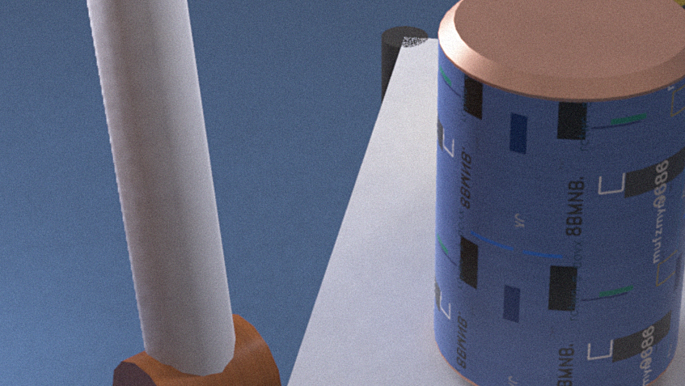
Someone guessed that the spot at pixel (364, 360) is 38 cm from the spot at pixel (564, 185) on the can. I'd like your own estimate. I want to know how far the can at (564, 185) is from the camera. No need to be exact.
52 cm.
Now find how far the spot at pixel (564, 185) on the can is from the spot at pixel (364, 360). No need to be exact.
Approximately 10 cm.
